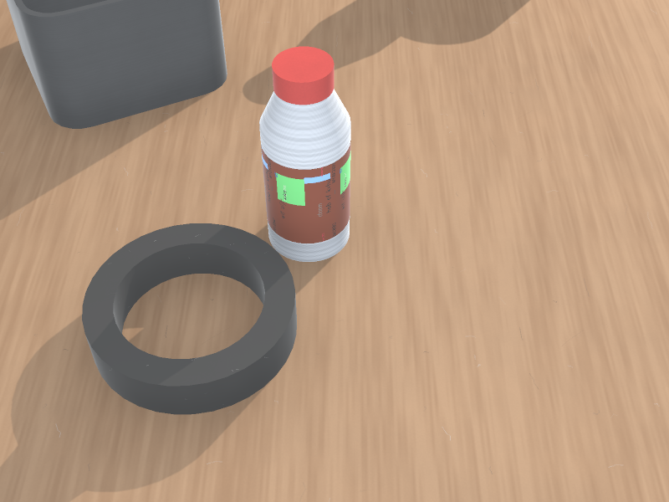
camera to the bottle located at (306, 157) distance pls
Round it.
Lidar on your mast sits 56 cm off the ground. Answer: Roughly 43 cm.
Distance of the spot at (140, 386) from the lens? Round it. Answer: Roughly 41 cm.
